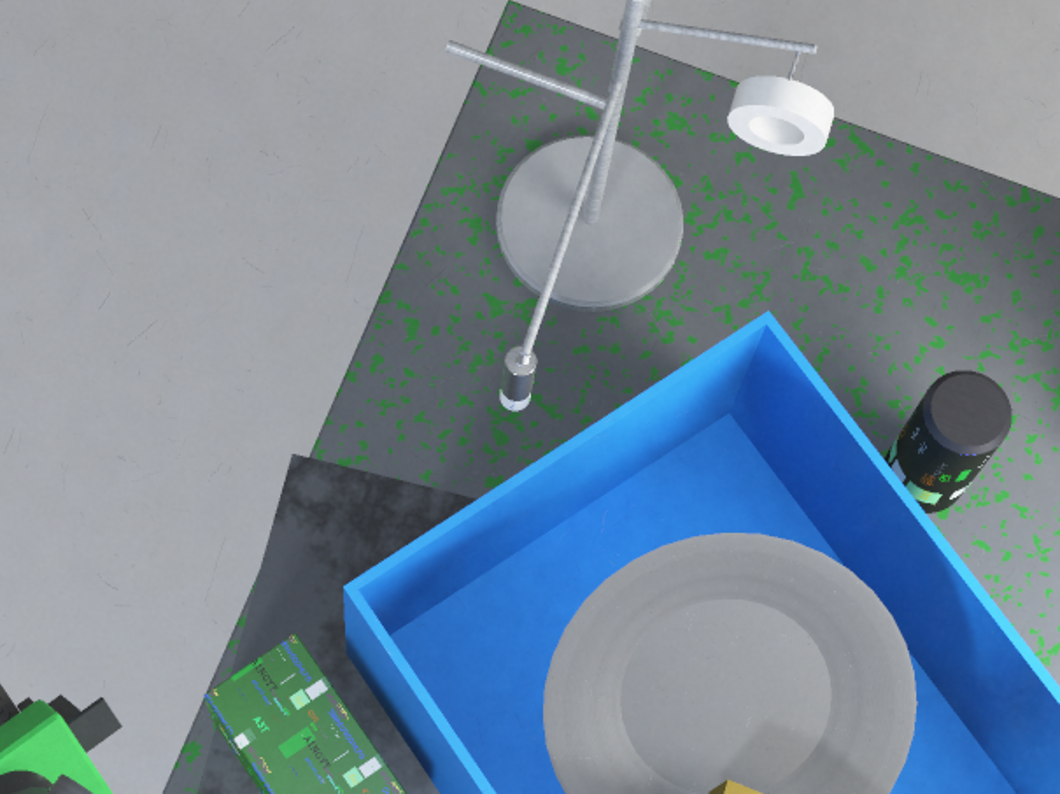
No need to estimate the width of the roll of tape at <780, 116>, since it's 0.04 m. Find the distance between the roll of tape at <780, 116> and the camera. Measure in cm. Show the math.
True span ≈ 4.0 cm, as given
Edge pixels: (732, 101), (829, 130)
Span in pixels = √((829 − 732)² + (130 − 101)²) = 101 px
Focal length ≈ 2500 px
Depth = focal length × true span / span in pixels = 2500 × 4.0 / 101 = 99.0 cm
